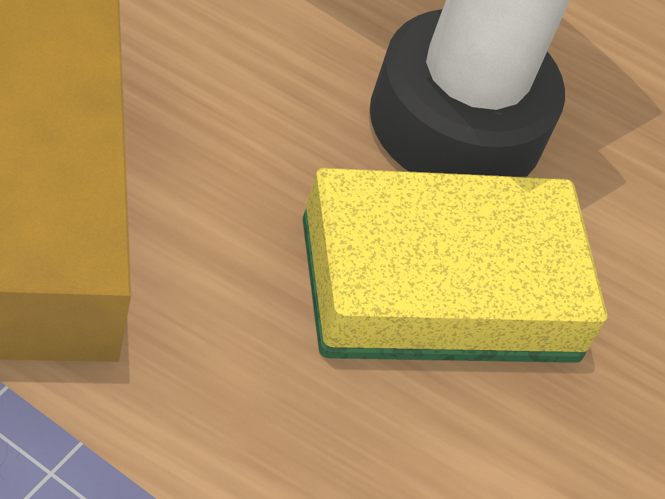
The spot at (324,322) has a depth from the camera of 542 mm.
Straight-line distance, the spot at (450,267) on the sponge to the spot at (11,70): 163 mm.
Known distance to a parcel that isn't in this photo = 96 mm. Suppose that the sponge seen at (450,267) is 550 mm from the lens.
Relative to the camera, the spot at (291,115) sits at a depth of 617 mm.
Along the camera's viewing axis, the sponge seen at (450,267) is 550 mm out.
